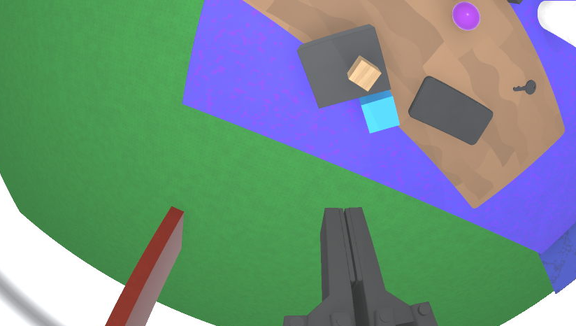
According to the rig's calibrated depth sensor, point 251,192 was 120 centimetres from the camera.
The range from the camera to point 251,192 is 120 centimetres.
